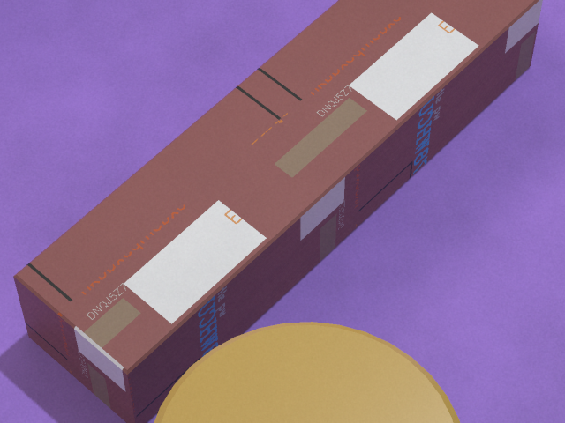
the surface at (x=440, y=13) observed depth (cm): 58.1
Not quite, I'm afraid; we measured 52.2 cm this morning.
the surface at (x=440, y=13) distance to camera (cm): 52.2
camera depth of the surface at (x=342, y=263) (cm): 51.7
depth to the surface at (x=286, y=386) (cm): 38.2
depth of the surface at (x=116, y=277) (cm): 47.4
